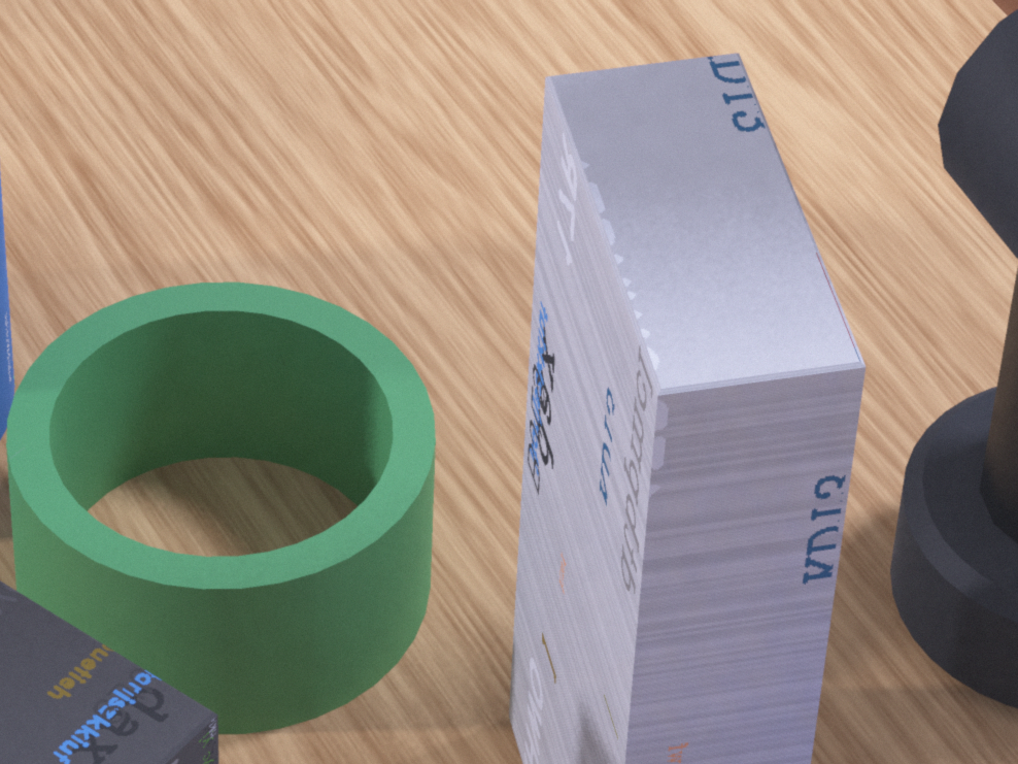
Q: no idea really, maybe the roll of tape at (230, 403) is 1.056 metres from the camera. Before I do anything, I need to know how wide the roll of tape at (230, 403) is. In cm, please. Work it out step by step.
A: Distance from the camera: about 91.8 cm
Opposite edges: (10, 508), (433, 508)
Apparent size = 433 - 10 = 423 px
Focal length: about 4170 px
Actual size = distance from the camera * apparent size / focal length = 91.8 * 423 / 4170 = 9.3 cm
